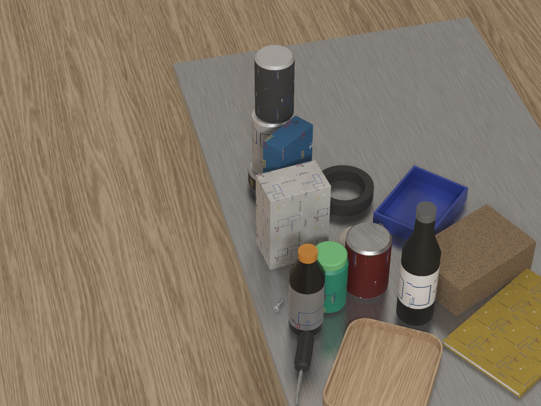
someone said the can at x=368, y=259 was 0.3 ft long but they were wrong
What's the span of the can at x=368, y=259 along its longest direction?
It's about 0.4 ft long.
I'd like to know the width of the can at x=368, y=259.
0.2 ft, roughly.
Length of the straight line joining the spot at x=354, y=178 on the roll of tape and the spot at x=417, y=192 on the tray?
Roughly 0.4 ft.
